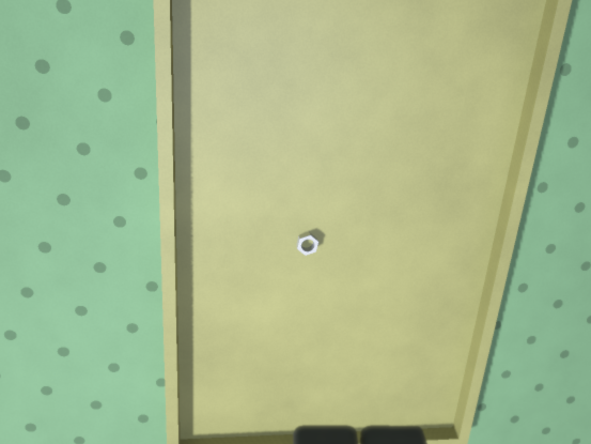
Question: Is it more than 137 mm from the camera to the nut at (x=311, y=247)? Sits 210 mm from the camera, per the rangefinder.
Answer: Yes.

